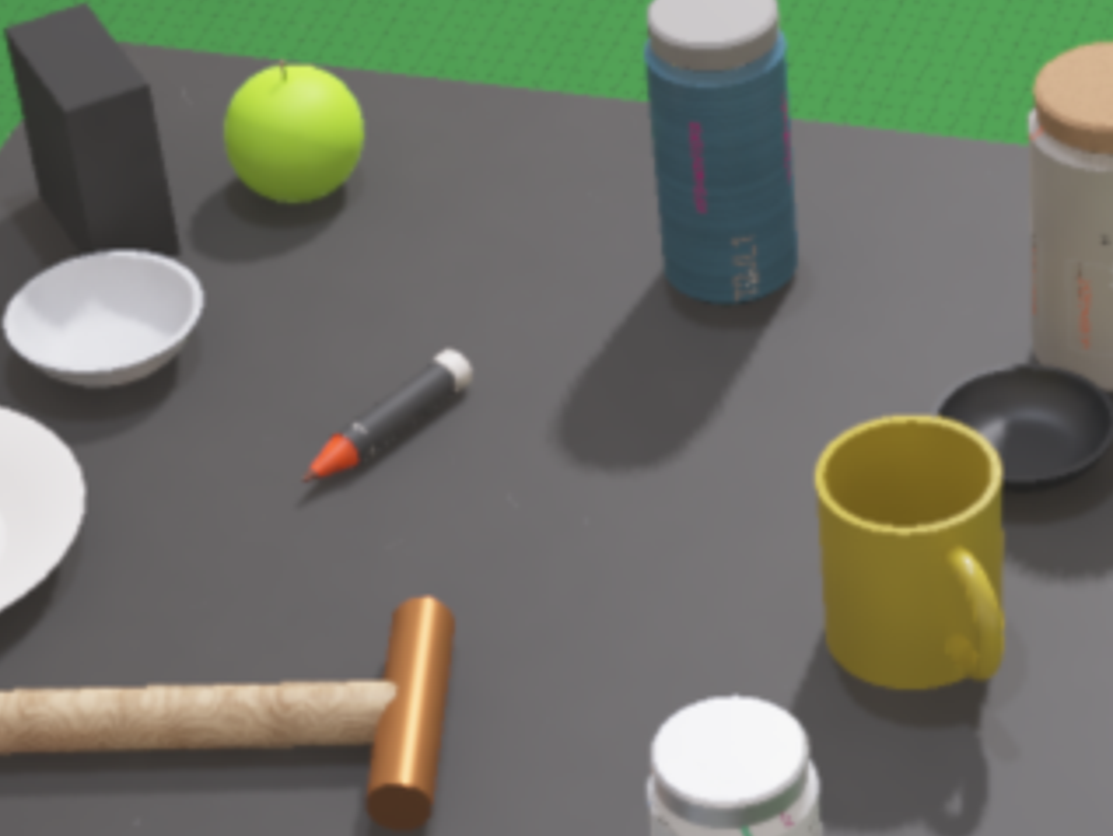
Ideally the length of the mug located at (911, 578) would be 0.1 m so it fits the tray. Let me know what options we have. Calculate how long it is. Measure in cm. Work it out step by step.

Depth ≈ 158.3 cm
Edge pixels: (906, 417), (914, 686)
Size in the image = √((914 - 906)² + (686 - 417)²) = 269 px
Focal length ≈ 3900 px
Real size = depth · size in the image / focal length = 158.3 · 269 / 3900 = 10.9 cm
